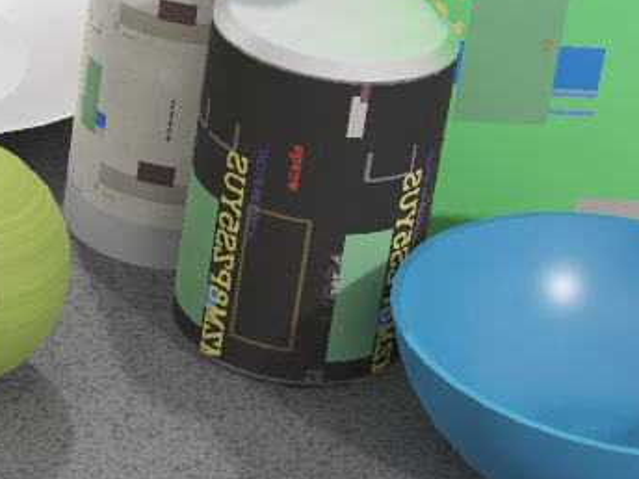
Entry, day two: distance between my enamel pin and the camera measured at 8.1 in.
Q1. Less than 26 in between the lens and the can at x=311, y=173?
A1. No

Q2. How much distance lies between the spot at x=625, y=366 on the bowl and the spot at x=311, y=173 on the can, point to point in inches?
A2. The spot at x=625, y=366 on the bowl and the spot at x=311, y=173 on the can are 5 in apart.

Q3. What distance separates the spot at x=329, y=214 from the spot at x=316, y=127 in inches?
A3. A straight line from the spot at x=329, y=214 to the spot at x=316, y=127 would be 1.1 in long.

